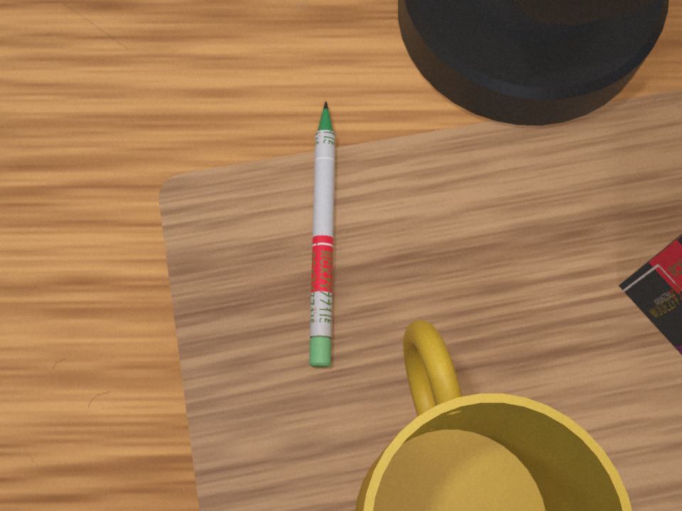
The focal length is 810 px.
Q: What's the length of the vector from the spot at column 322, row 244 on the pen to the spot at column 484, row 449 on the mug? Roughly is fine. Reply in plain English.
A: About 0.12 m.
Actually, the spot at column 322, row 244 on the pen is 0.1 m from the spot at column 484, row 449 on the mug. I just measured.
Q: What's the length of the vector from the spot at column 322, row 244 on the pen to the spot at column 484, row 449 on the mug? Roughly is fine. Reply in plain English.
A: 0.1 m
